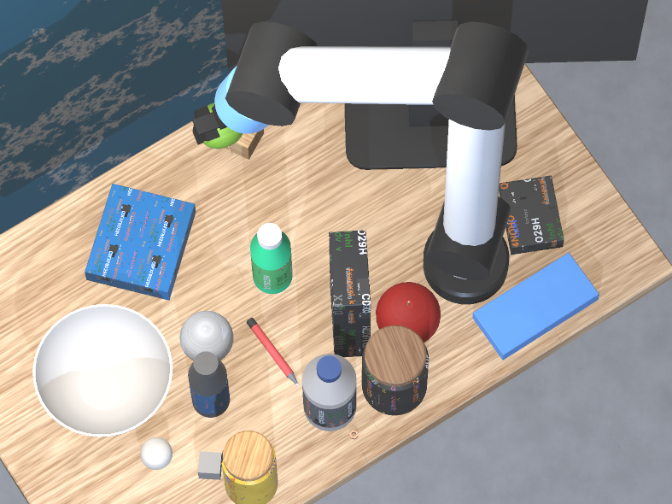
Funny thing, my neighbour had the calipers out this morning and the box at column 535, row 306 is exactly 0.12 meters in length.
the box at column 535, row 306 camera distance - 3.18 meters
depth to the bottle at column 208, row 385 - 3.06 meters
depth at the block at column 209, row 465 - 3.11 meters
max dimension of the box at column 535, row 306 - 0.12 meters
